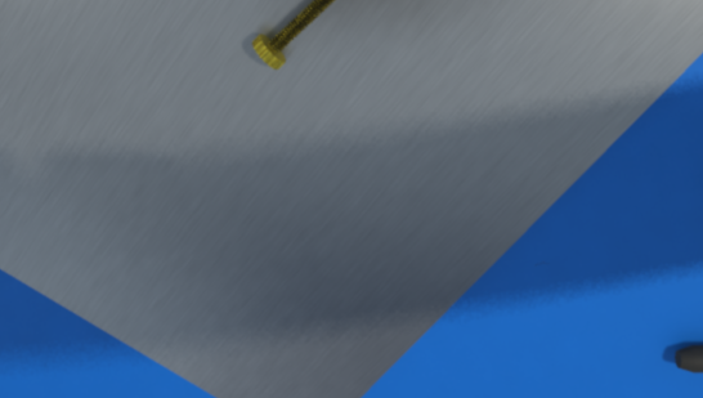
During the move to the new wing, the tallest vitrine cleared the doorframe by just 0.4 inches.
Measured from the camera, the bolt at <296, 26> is 12.2 inches away.
